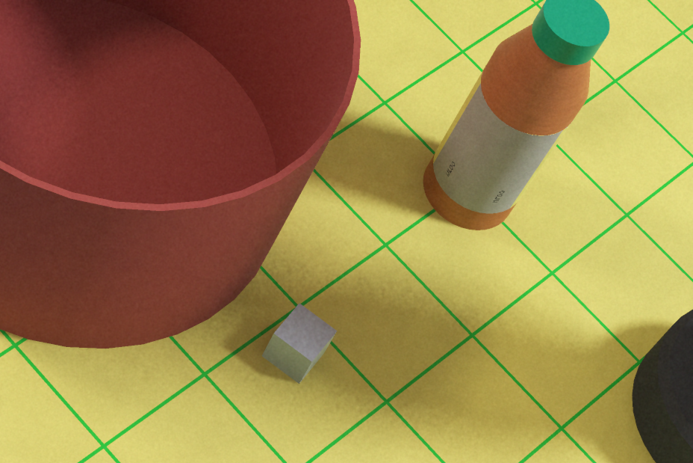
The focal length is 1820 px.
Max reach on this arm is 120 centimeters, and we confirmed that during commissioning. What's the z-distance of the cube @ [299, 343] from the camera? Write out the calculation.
Actual size ≈ 2.2 cm
Edge pixels: (278, 328), (319, 358)
Apparent size = √((319 - 278)² + (358 - 328)²) = 51 px
Depth = focal length × actual size / apparent size = 1820 × 2.2 / 51 = 78.5 cm
